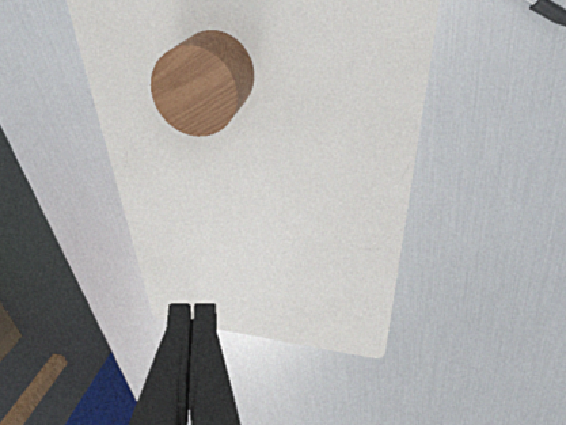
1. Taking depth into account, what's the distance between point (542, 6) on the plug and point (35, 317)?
201.6 centimeters.
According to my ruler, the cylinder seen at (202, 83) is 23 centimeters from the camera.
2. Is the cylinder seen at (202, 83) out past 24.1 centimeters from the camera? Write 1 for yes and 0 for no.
0
